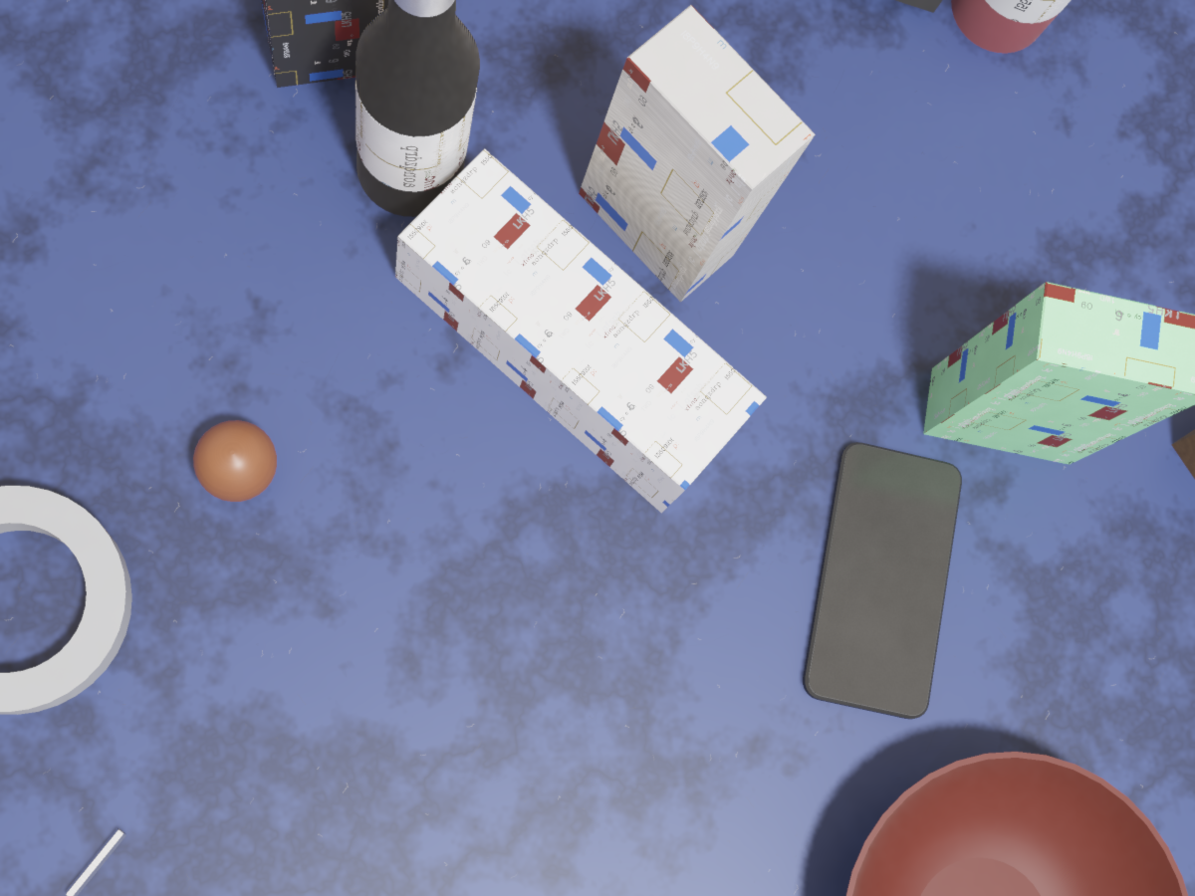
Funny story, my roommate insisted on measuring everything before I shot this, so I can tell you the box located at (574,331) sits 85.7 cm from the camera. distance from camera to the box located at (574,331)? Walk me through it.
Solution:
Depth ≈ 85.7 cm, as given
No estimate is needed, so the answer is 85.7 cm.
